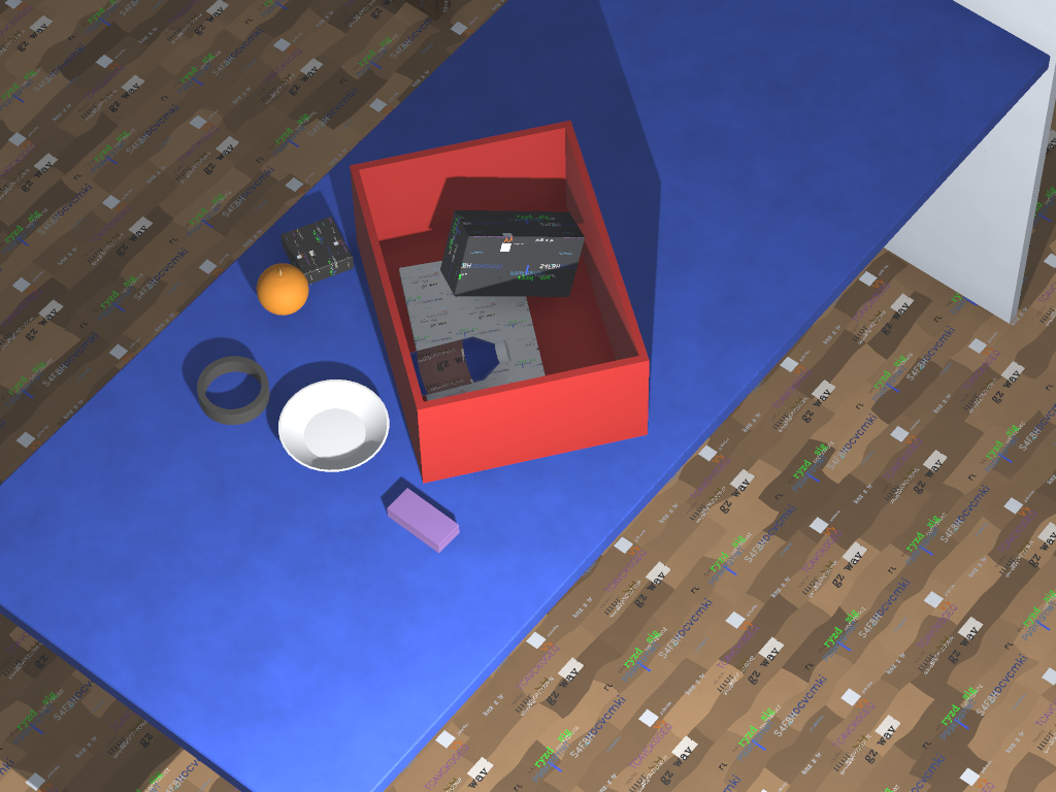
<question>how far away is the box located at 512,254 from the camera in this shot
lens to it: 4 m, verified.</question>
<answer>4 m.</answer>
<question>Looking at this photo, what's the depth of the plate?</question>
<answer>3.99 m.</answer>
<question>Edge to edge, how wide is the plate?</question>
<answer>0.13 m.</answer>
